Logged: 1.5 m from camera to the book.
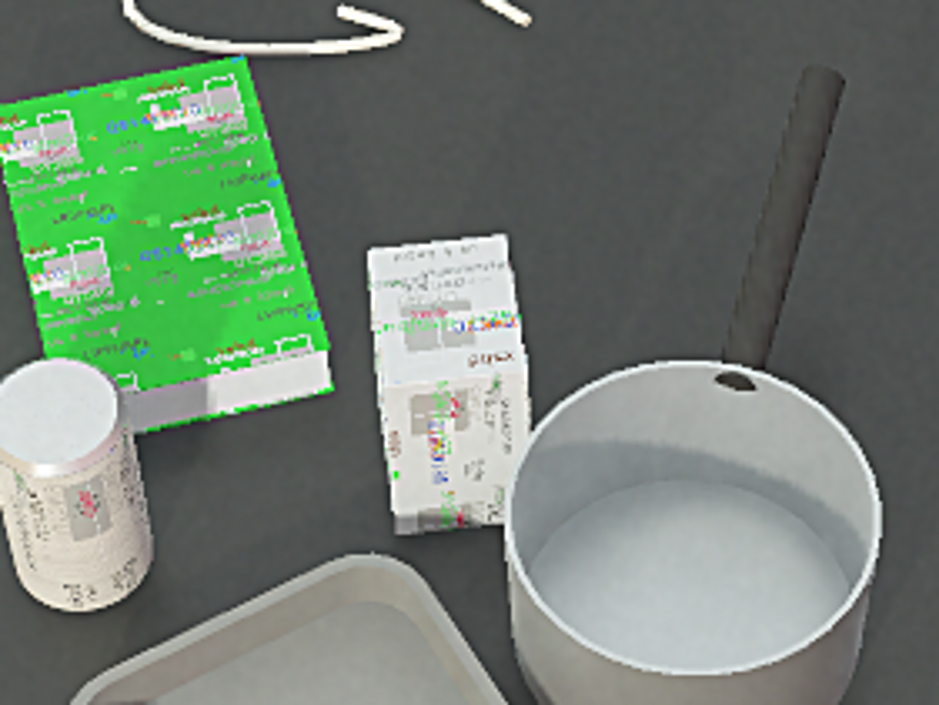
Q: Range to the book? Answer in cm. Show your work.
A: Depth = 150.0 cm (as stated)
There's nothing to calculate: the depth is 150.0 cm.
